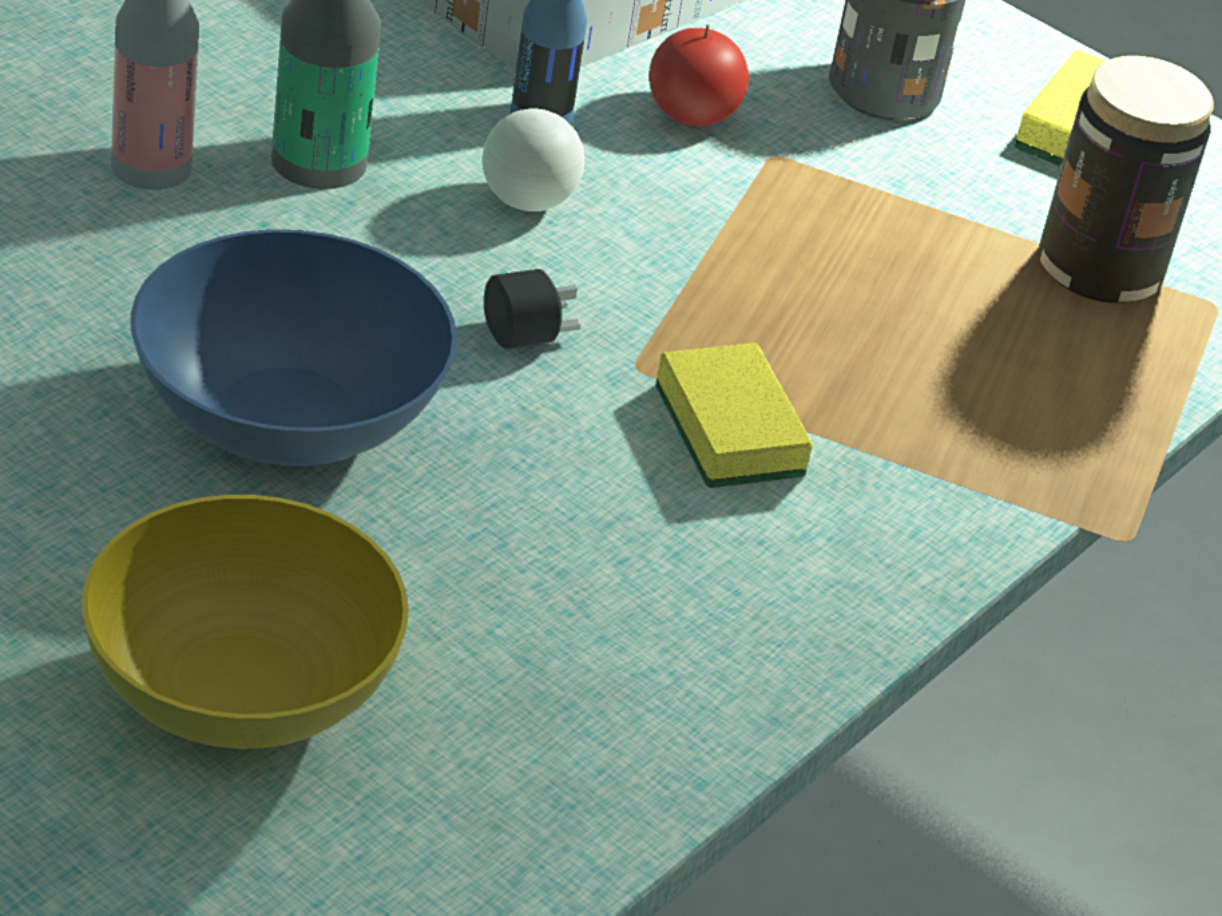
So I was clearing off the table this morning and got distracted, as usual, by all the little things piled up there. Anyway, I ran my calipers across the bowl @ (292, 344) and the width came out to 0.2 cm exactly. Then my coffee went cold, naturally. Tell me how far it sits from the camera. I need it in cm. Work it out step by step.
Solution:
0.2 cm can't be right, so I'll go by the picture.
Physical size ≈ 18.2 cm
Opposite edges: (135, 347), (455, 347)
Apparent size = 455 − 135 = 320 px
Focal length ≈ 2880 px
Depth = focal length × physical size ÷ apparent size = 2880 × 18.2 ÷ 320 = 163.8 cm
